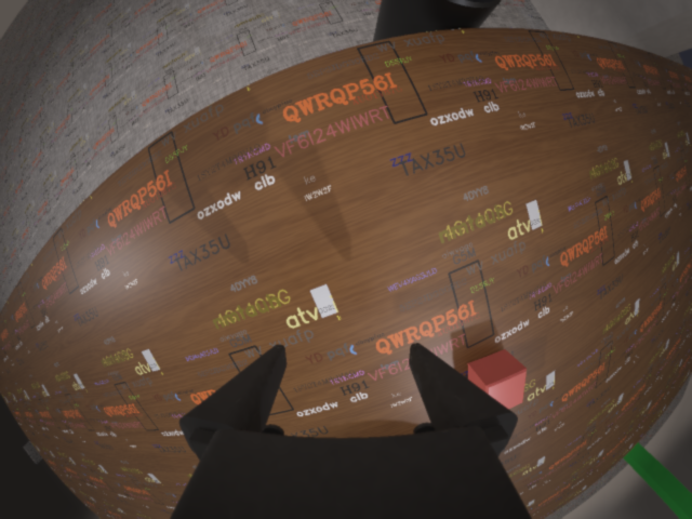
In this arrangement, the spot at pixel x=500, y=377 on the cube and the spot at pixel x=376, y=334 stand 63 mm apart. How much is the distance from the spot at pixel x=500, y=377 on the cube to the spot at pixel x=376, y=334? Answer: 63 mm.
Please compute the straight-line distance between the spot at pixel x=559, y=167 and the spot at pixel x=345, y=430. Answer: About 186 mm.
